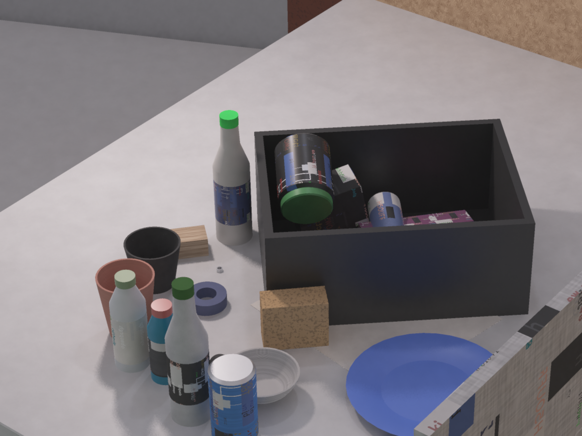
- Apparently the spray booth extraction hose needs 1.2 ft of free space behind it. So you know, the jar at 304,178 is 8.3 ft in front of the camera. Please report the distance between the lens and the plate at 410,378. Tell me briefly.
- Depth: 7.9 ft.
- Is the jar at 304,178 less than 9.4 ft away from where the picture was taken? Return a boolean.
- true
